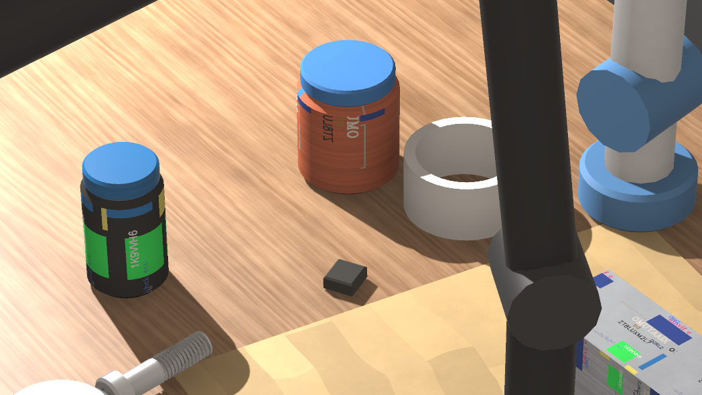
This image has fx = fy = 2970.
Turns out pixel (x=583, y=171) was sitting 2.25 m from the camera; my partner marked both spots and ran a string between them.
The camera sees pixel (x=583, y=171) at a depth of 2.25 m.
